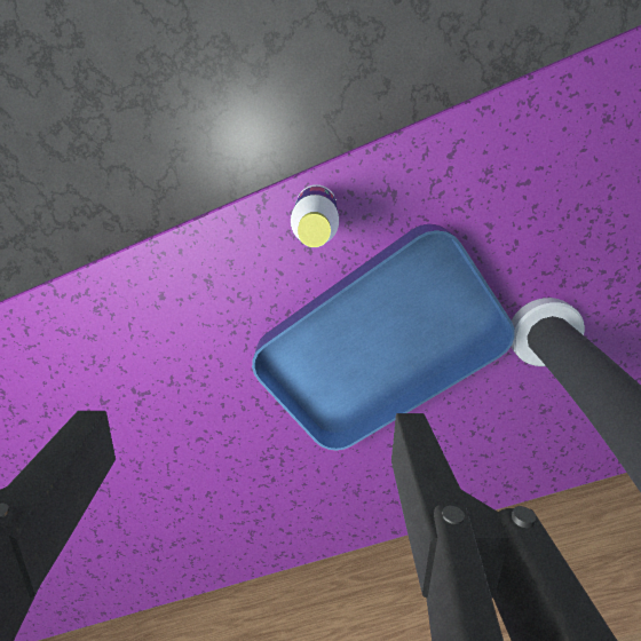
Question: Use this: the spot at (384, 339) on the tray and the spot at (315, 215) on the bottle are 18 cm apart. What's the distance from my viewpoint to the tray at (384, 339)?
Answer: 43.8 cm

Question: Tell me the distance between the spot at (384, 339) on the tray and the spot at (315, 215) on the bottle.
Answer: 18 cm

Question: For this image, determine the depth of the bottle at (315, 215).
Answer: 29.3 cm

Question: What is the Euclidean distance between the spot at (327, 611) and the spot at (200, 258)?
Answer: 51 cm

